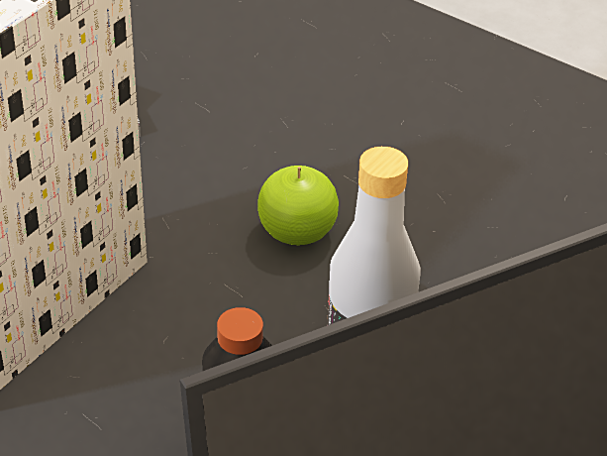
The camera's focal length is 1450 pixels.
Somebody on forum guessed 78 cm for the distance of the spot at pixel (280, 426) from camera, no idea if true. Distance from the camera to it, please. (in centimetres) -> Roughly 81.6 cm from the viewpoint.
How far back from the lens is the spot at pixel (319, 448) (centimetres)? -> It's roughly 84.2 cm from the lens.
